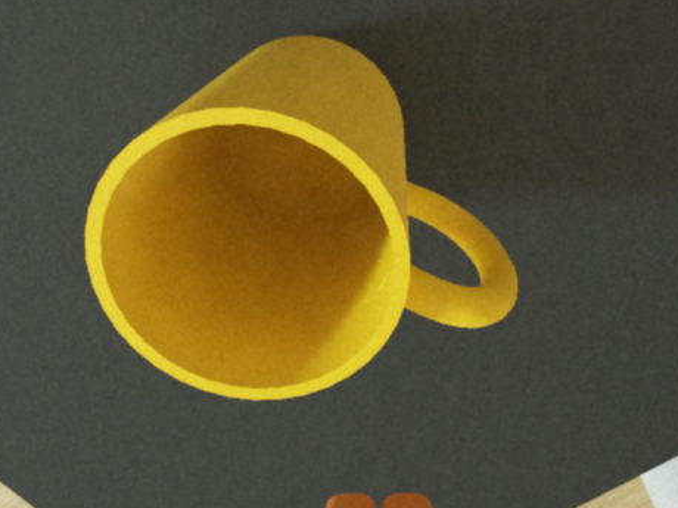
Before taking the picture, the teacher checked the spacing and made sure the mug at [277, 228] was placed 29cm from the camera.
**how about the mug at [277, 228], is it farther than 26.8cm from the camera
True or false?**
true

